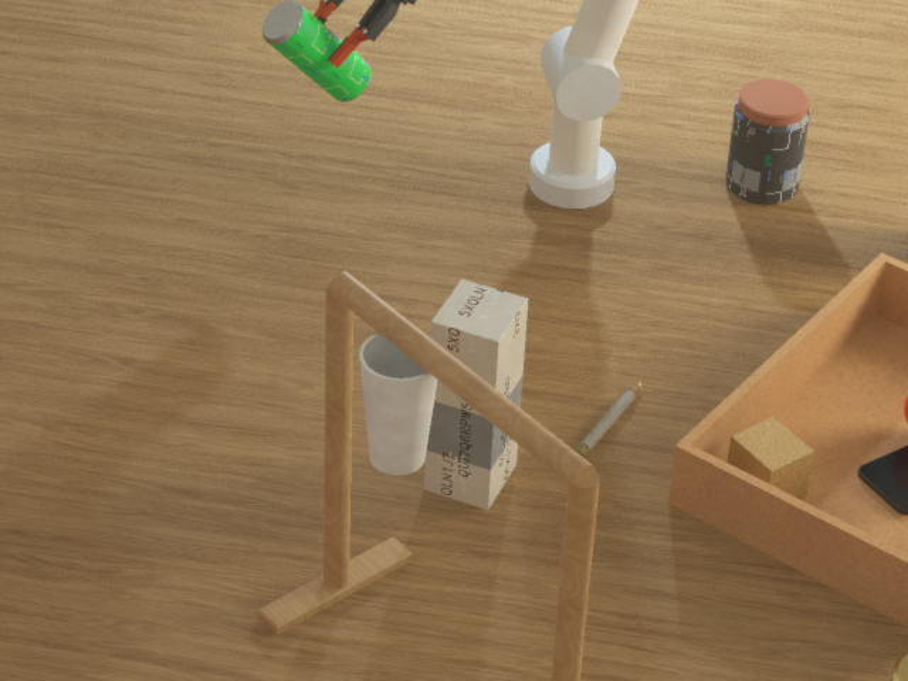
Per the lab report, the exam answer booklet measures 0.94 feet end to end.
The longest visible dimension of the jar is 0.5 feet.
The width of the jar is 0.3 feet.
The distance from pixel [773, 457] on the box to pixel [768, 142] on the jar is 1.6 feet.
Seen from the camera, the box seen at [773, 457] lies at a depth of 8 feet.
